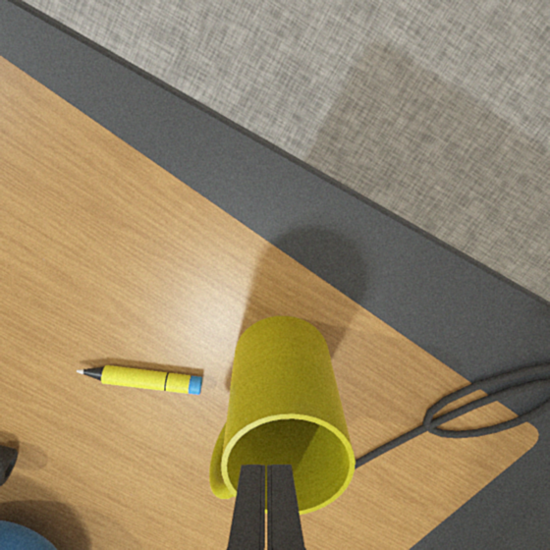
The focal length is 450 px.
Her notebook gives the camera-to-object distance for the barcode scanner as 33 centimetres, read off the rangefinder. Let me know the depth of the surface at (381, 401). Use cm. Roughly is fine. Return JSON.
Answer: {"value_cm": 38}
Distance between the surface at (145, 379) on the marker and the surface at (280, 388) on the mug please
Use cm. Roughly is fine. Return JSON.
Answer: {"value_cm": 14}
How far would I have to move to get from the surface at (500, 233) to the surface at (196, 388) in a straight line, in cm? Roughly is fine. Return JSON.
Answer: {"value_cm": 101}
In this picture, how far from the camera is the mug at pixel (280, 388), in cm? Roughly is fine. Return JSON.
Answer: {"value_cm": 26}
